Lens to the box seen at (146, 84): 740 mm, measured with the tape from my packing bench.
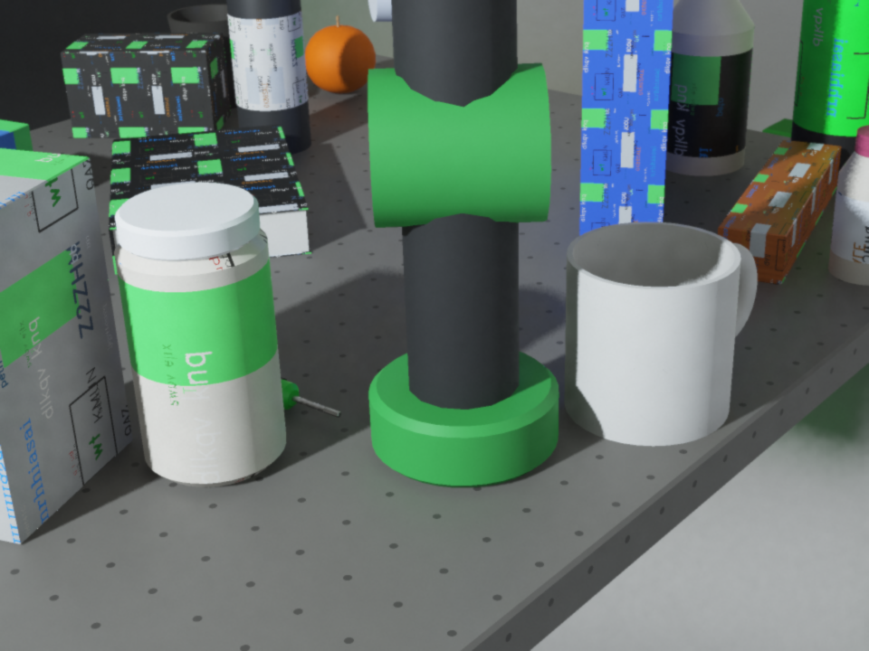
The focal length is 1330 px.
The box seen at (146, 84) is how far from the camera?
That's 740 mm.
